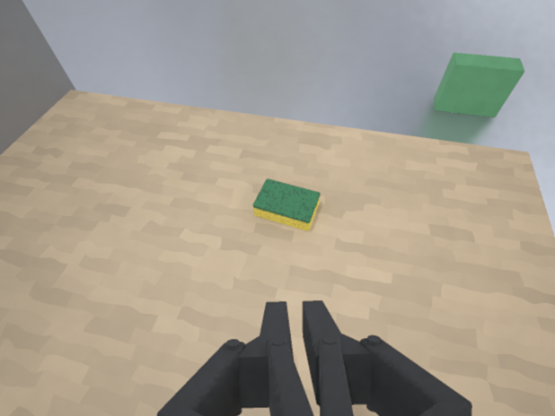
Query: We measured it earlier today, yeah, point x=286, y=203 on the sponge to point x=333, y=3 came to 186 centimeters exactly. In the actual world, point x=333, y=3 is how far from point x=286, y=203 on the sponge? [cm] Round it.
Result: 186 centimeters
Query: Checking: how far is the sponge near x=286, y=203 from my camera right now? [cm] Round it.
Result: 33 centimeters
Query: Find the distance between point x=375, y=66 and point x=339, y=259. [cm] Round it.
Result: 130 centimeters
